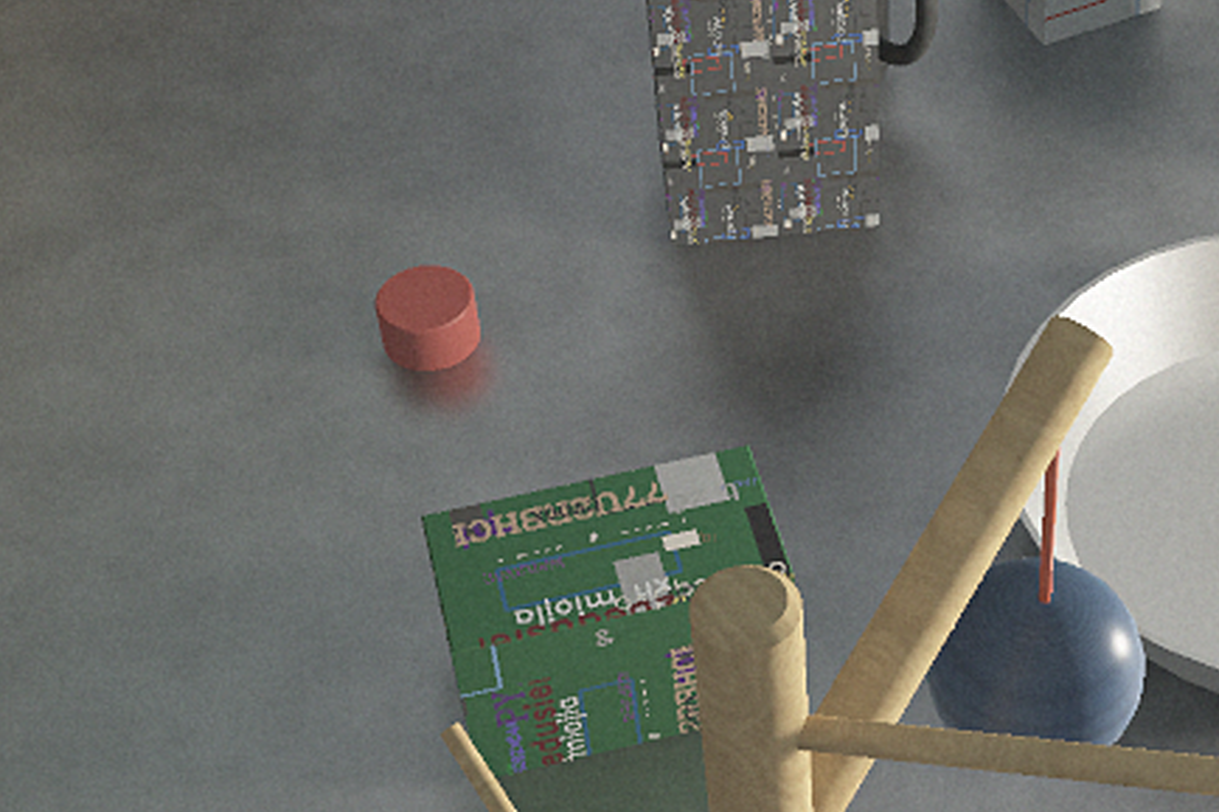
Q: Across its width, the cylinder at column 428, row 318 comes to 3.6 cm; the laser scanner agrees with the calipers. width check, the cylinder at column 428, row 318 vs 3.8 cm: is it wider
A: no
